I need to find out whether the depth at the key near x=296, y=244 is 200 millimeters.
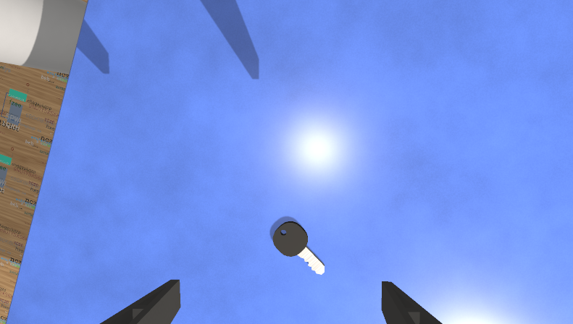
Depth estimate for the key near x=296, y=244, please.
Approximately 249 millimeters
